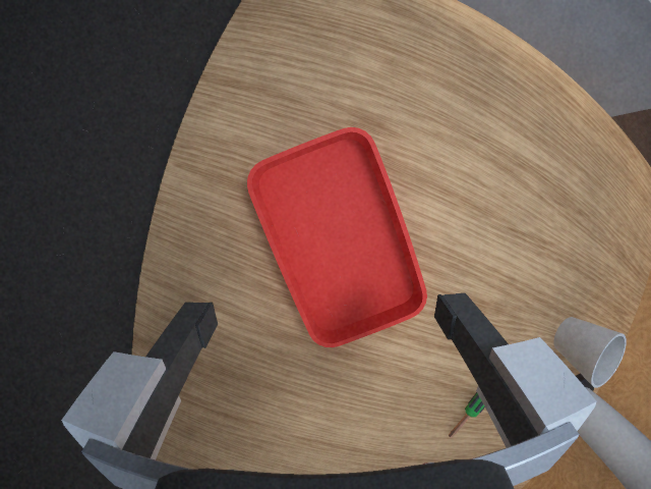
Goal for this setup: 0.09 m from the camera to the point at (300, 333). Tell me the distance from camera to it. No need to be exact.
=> Approximately 0.27 m
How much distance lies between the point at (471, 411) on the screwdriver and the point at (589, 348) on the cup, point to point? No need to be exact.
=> Approximately 0.16 m
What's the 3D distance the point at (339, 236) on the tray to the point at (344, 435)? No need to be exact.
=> Approximately 0.23 m
